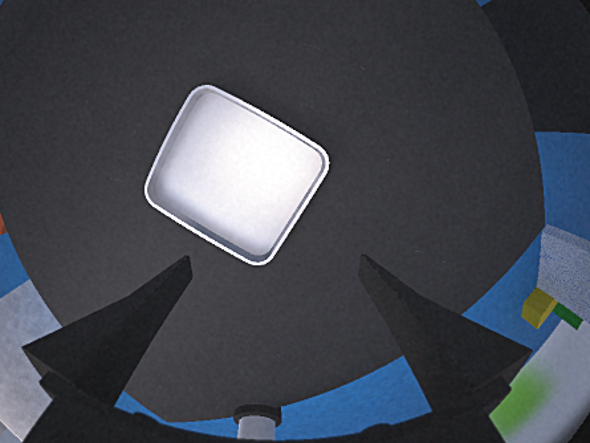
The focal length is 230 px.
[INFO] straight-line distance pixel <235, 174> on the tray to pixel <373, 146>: 14cm
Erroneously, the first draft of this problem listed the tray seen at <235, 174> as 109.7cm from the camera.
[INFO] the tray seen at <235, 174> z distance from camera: 20.9cm
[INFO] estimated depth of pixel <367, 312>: 26.9cm
